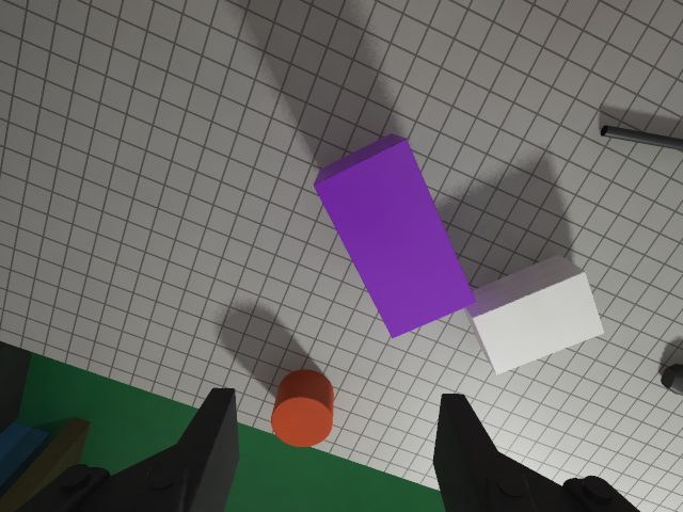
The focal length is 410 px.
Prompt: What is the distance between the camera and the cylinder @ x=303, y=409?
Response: 26 cm

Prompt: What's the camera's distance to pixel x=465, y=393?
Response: 29 cm

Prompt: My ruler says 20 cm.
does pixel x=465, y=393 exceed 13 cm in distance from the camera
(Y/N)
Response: Y

